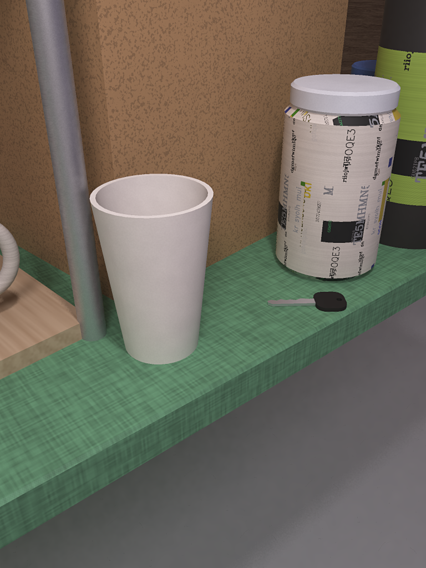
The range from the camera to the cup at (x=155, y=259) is 27.6 cm.
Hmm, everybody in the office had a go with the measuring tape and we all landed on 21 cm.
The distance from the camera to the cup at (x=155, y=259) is 21 cm.
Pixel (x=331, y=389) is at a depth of 92.7 cm.
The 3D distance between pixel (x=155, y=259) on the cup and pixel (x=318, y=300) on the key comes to 11.2 cm.
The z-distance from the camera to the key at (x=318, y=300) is 28.7 cm.
